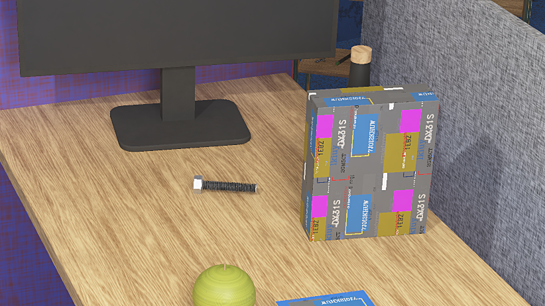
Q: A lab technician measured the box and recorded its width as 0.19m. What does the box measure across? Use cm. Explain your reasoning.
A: Real span ≈ 19.0 cm (your figure)
So the width is 19.0 cm.
